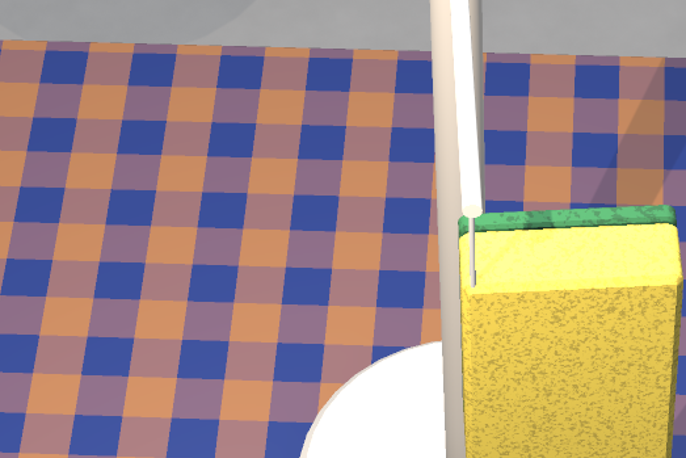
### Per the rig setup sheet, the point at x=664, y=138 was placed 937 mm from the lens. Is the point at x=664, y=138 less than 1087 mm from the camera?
yes

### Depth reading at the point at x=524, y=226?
Depth: 645 mm.

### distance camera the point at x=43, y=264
The camera is 917 mm from the point at x=43, y=264.

